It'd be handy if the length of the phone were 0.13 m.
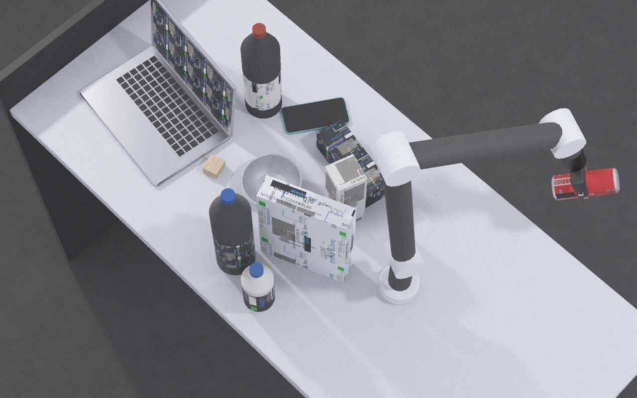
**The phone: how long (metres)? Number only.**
0.15

